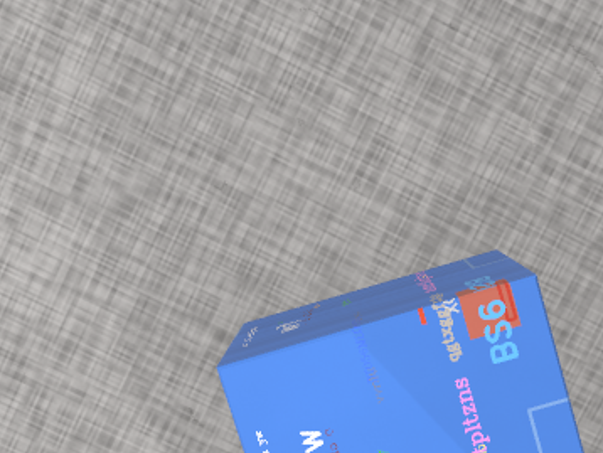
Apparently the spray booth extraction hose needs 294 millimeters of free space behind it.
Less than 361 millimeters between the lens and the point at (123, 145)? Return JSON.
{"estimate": true}

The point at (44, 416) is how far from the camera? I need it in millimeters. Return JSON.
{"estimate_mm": 244}

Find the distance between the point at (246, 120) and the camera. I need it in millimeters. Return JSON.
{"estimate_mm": 228}

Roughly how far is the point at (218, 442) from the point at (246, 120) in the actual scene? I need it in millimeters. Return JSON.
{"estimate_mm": 116}

